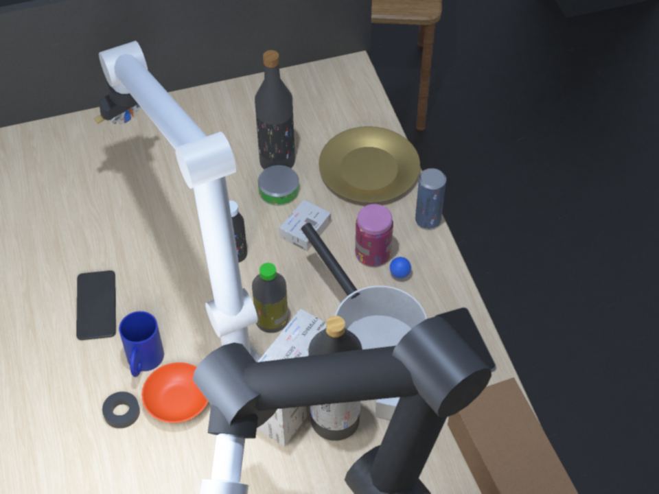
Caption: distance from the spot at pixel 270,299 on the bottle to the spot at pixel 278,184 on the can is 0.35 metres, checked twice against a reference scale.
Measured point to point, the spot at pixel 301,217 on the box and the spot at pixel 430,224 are 0.26 metres apart.
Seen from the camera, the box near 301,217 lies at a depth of 2.24 metres.
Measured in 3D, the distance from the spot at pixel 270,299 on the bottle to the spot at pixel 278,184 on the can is 0.35 metres.
